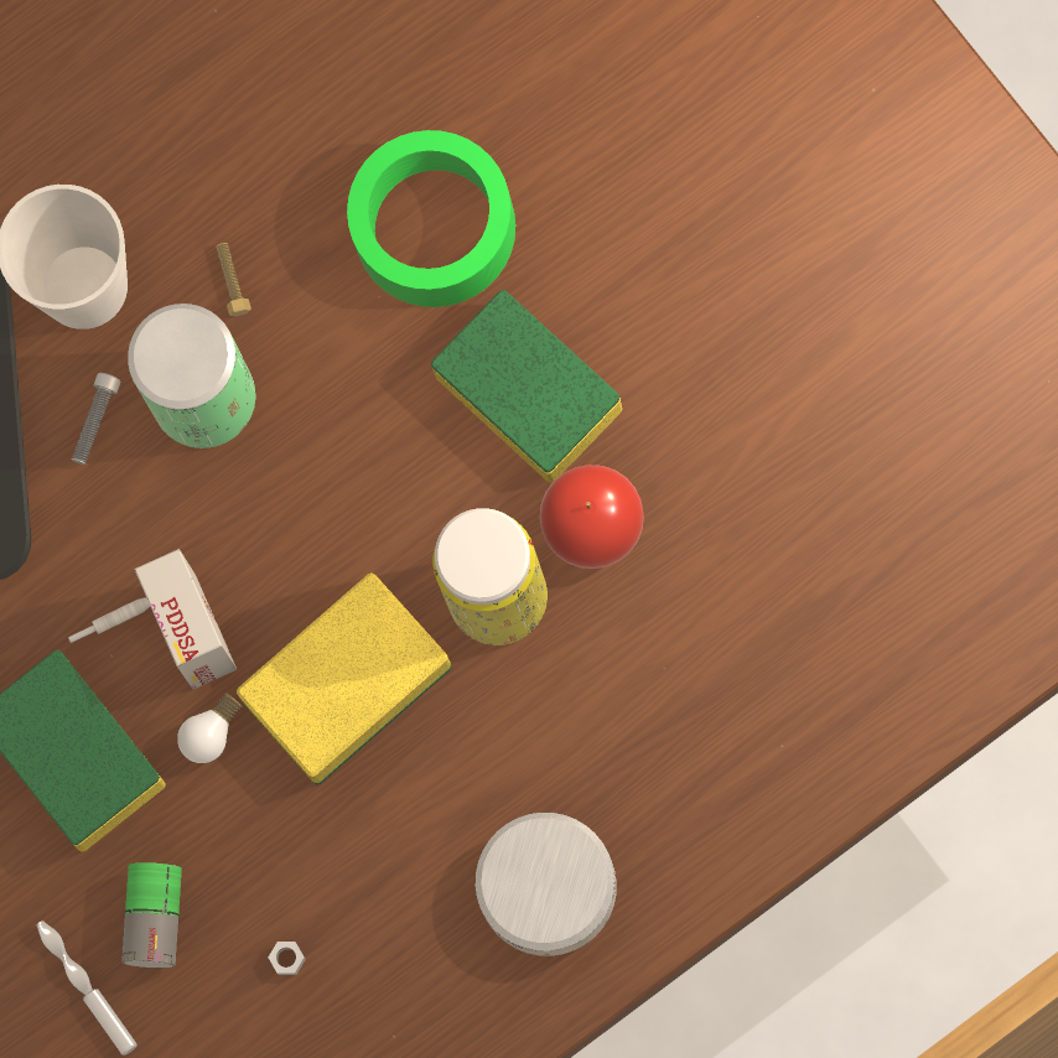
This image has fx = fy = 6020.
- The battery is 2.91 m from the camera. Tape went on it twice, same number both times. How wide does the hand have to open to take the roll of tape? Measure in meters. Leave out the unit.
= 0.08
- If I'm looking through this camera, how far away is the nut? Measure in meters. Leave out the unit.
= 2.92
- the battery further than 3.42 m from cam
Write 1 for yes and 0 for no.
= 0
